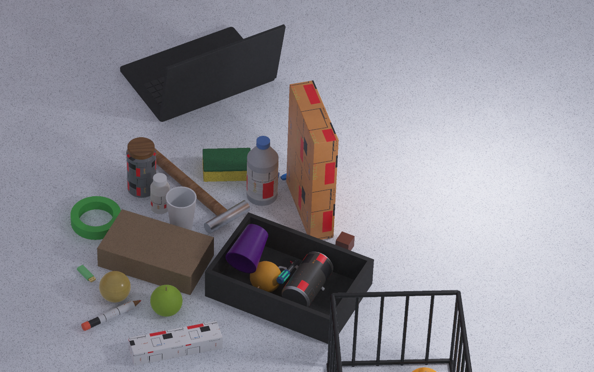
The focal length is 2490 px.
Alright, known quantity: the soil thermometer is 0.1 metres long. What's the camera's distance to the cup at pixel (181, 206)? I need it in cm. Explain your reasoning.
Actual size ~ 8.6 cm
Edges: (177, 225), (182, 186)
Size in the image = sqrt((182 - 177)**2 + (225 - 186)**2) = 39 px
Distance = focal length * actual size / size in the image = 2490 * 8.6 / 39 = 549.1 cm
